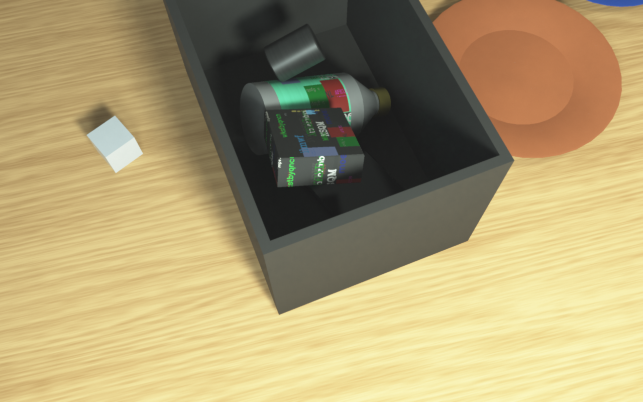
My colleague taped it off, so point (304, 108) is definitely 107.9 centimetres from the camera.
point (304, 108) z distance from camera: 107.9 centimetres
